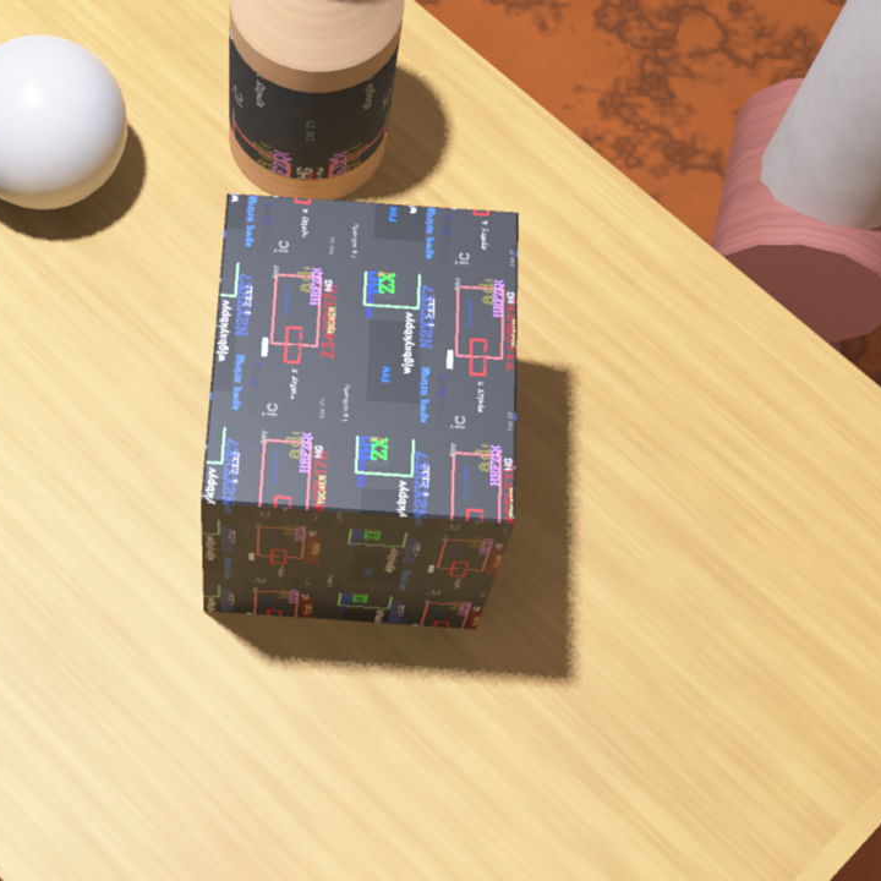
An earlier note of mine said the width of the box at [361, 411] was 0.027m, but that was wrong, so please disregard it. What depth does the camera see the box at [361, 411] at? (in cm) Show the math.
Real size ≈ 8.4 cm
Edge pixels: (209, 401), (516, 422)
Size in the image = sqrt((516 - 209)^2 + (422 - 401)^2) = 308 px
Focal length ≈ 1930 px
Distance from the camera = focal length * real size / size in the image = 1930 * 8.4 / 308 = 52.6 cm
